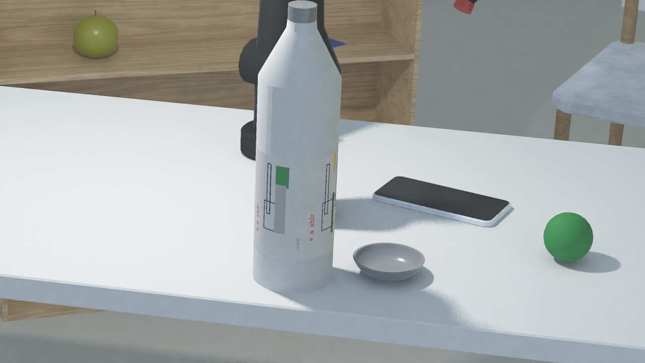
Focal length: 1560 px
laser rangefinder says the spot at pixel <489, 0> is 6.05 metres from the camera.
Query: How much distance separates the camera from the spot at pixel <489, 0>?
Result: 6.05 metres.
